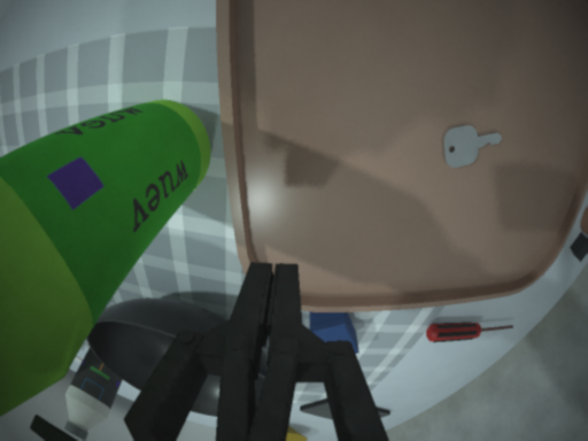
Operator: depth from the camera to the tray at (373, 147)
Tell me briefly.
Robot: The camera is separated from the tray at (373, 147) by 0.125m.
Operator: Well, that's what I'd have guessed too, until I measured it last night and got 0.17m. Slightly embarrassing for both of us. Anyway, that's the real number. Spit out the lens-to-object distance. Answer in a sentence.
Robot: Seen from the camera, the tray at (373, 147) lies at a depth of 0.17m.
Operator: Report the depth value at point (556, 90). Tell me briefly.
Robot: The depth at point (556, 90) is 0.123m.
